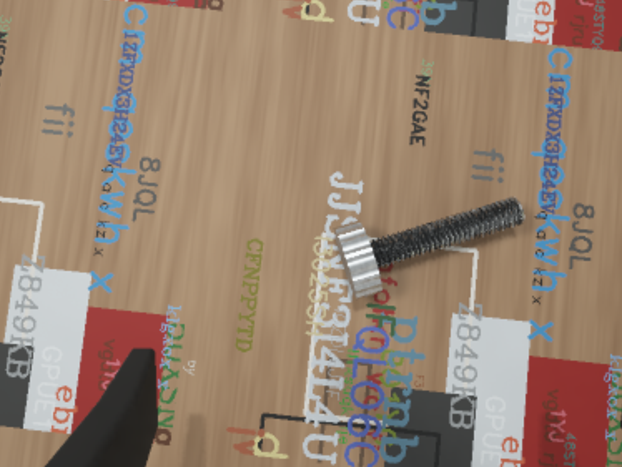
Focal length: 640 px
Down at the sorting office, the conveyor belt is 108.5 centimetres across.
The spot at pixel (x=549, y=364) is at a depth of 22.3 centimetres.
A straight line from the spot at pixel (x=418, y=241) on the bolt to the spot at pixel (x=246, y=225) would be 5.8 centimetres long.
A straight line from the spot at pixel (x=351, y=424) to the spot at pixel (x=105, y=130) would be 13.1 centimetres long.
